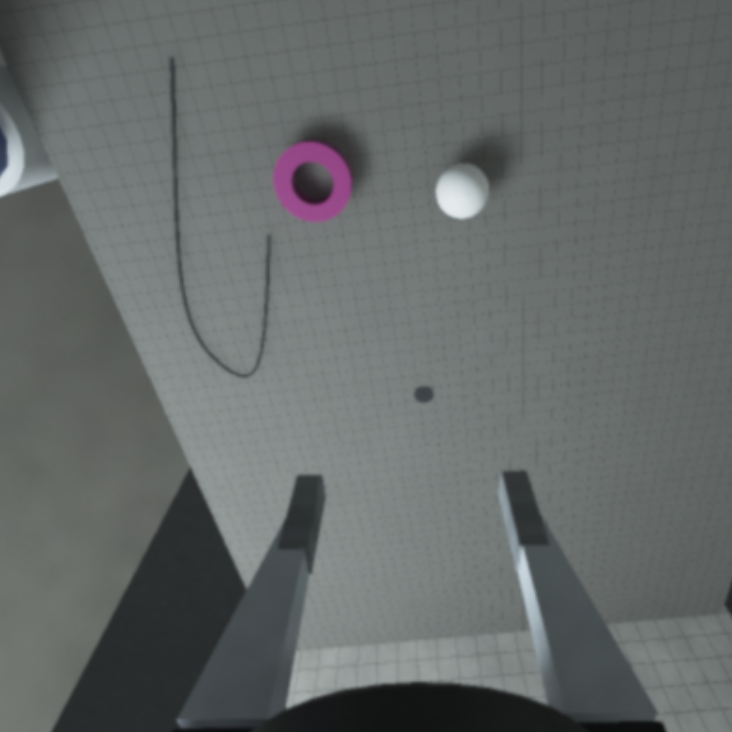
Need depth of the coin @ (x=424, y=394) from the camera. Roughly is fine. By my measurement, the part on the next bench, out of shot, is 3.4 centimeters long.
Approximately 48 centimeters
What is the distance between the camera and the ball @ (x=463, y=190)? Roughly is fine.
Approximately 34 centimeters
